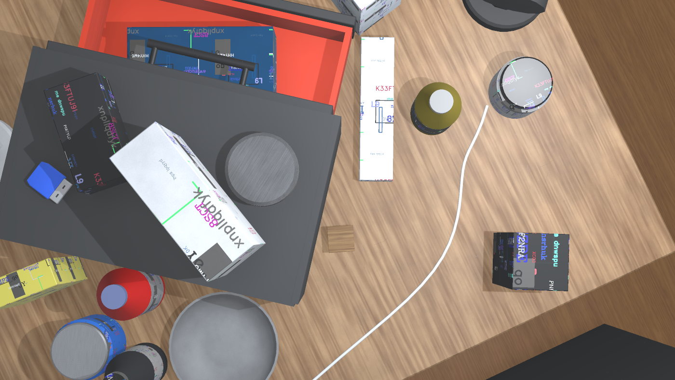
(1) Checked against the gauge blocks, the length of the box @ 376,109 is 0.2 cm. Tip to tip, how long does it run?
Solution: I think there's been a mix-up: it looks like 0.2 metres, not 0.2 cm.
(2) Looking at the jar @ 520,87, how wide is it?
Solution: about 0.07 metres
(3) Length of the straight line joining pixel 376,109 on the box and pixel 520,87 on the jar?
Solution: about 0.2 metres
